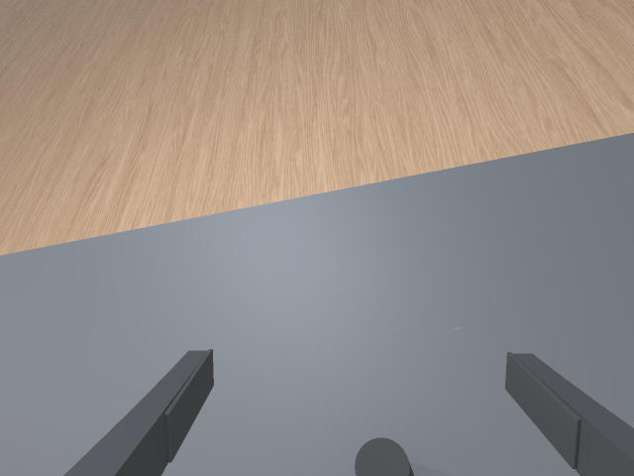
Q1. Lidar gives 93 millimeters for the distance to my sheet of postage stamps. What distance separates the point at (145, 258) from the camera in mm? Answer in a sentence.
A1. It's 349 millimeters away.

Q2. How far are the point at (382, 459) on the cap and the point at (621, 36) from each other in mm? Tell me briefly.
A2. Close to 1932 millimeters.

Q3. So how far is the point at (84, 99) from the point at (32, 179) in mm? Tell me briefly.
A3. ~588 millimeters

